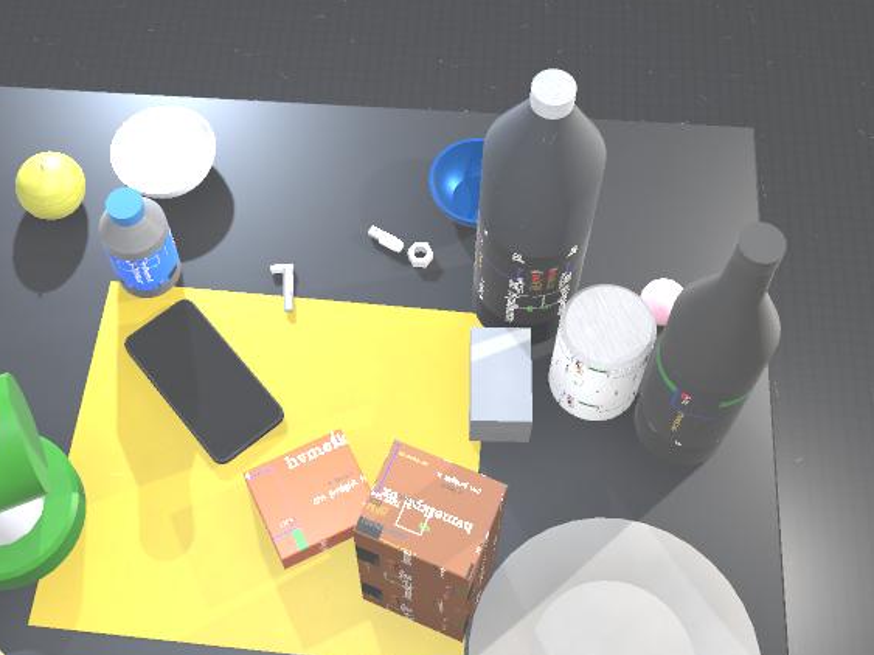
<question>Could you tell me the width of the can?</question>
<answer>6.9 cm.</answer>
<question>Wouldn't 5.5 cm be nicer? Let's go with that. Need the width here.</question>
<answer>6.9 cm.</answer>
